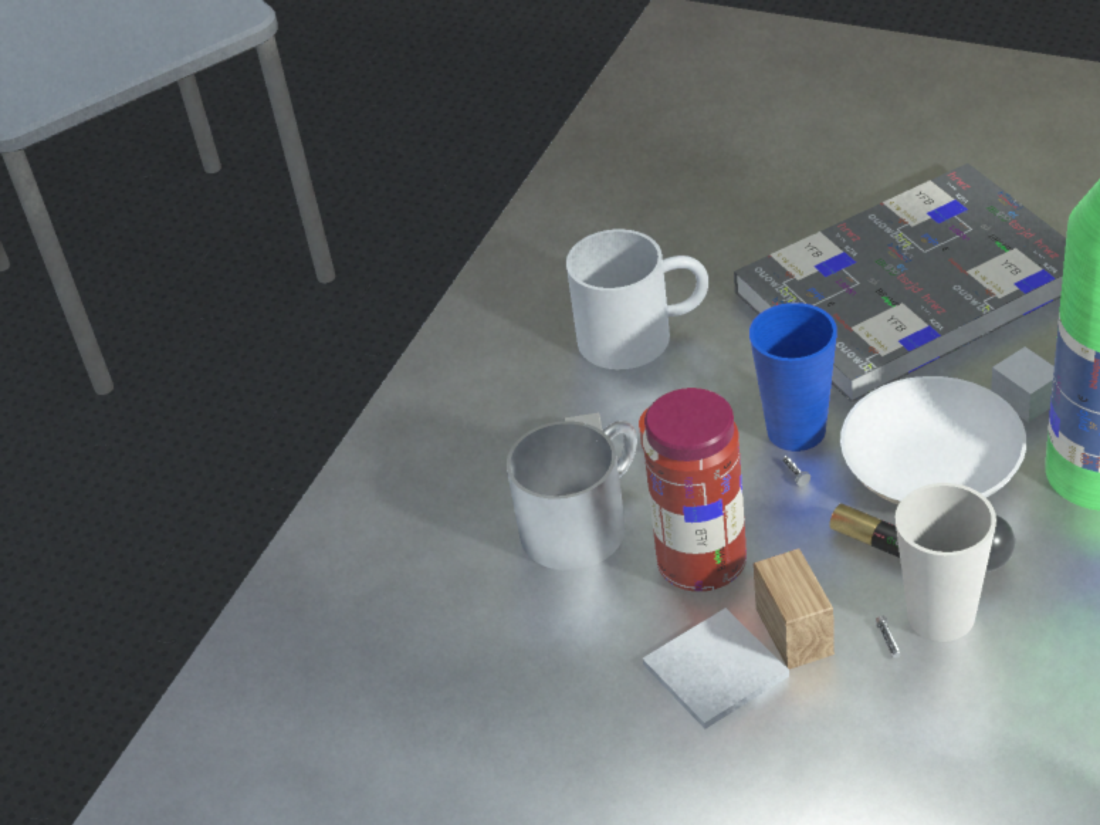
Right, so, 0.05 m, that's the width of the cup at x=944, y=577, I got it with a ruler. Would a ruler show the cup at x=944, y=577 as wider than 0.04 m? Yes
